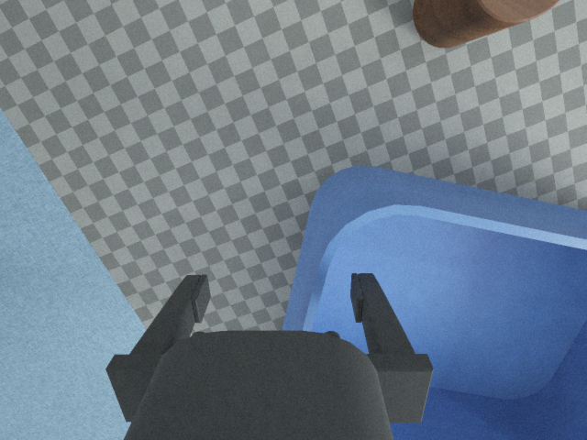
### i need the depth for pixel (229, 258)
about 0.216 m

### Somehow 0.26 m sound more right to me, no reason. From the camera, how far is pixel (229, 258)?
about 0.216 m

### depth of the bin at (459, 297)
about 0.221 m

